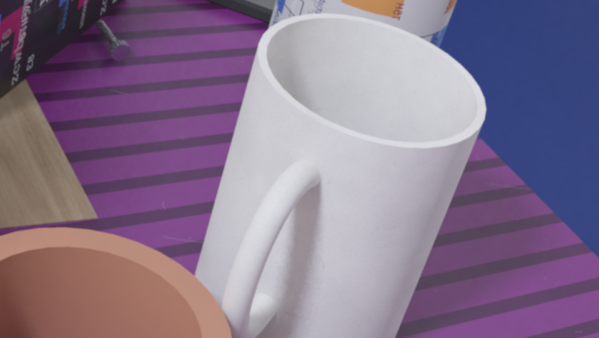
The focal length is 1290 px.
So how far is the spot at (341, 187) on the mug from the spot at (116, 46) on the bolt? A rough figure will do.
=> 22 centimetres
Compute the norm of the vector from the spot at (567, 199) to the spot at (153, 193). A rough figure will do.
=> 178 centimetres
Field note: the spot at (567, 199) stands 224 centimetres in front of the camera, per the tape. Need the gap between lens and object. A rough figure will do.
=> 224 centimetres
